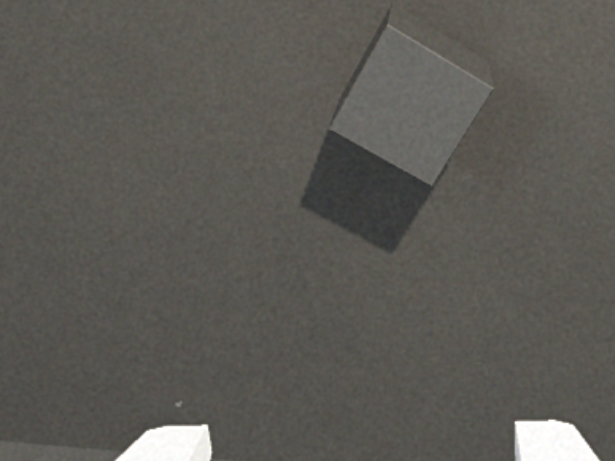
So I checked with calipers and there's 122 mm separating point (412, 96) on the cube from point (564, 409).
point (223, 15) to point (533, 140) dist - 87 mm.
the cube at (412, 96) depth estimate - 202 mm.
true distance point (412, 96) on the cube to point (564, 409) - 122 mm.
